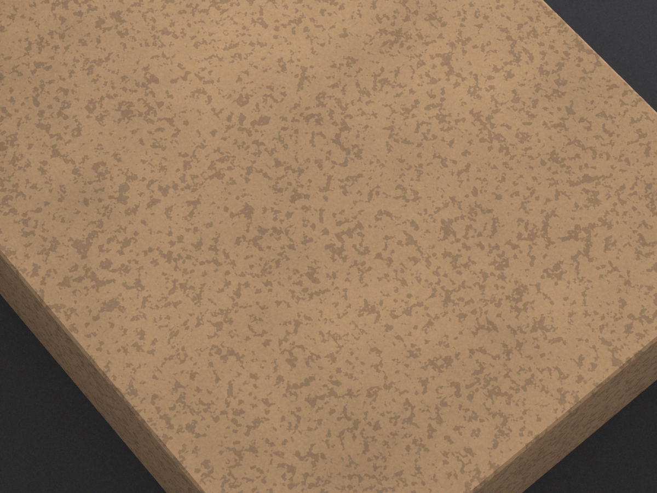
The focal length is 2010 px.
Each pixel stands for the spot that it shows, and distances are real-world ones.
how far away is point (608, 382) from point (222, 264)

Roughly 107 millimetres.

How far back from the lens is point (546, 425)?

It's about 519 millimetres away.

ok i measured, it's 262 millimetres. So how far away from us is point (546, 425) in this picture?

That's given as 262 millimetres.

